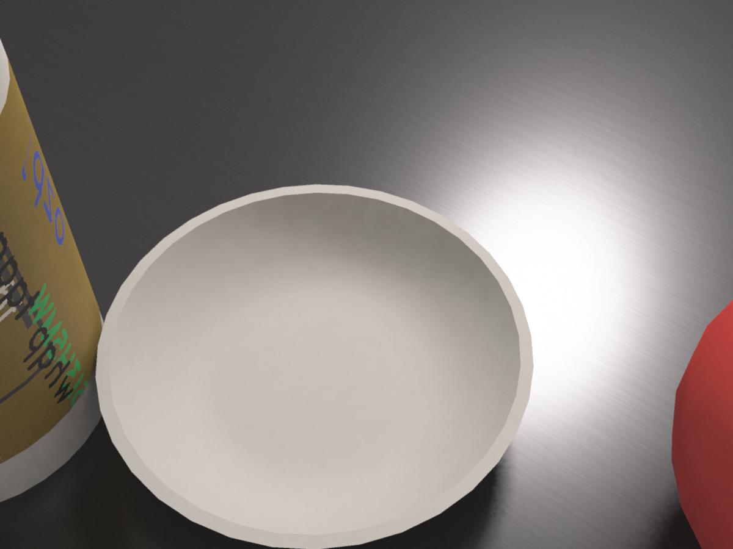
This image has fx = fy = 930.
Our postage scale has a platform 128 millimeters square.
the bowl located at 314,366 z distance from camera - 231 millimeters
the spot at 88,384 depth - 215 millimeters
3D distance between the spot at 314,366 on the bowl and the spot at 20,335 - 74 millimeters
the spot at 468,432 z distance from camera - 211 millimeters
